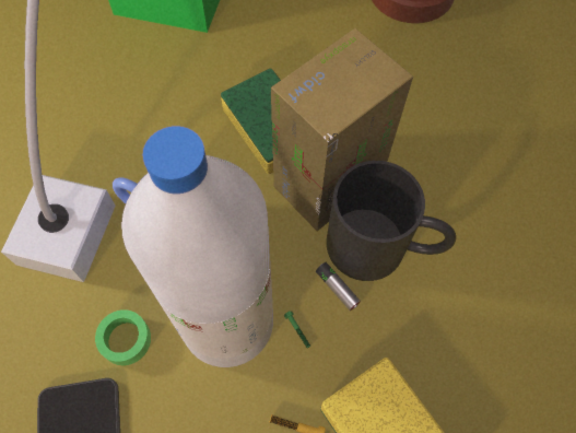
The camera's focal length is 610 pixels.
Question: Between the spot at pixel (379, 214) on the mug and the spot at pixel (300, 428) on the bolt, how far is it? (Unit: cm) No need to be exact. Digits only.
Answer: 22

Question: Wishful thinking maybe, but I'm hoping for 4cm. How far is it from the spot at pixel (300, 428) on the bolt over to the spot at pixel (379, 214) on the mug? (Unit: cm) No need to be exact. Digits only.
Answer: 22

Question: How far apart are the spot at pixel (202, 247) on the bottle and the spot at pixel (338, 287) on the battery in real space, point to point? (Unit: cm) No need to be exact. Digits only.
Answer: 27

